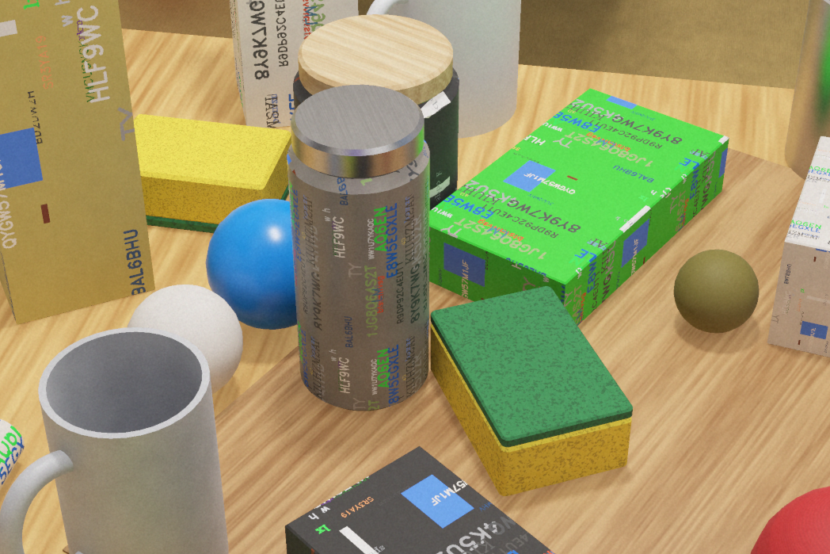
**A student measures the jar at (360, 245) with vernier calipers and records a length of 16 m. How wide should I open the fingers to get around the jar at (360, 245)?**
I'd say 6 centimeters.

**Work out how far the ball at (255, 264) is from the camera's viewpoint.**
About 78 centimeters from the camera.

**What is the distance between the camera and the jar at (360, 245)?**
Its depth is about 71 centimeters.

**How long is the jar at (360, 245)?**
It looks closer to 16 centimeters, so I'd double-check that 16 m.

